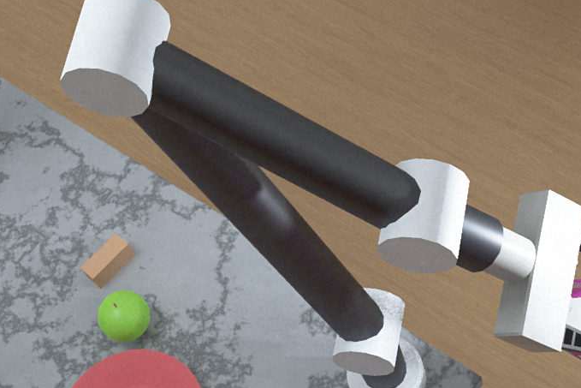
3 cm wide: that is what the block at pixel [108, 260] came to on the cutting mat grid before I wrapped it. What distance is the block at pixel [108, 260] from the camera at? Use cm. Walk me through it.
True size ≈ 3.0 cm (your figure)
Opposite edges: (98, 251), (118, 271)
Size in the image = √((118 - 98)² + (271 - 251)²) = 28 px
Focal length ≈ 1350 px
Distance = focal length × true size / size in the image = 1350 × 3.0 / 28 = 144.6 cm
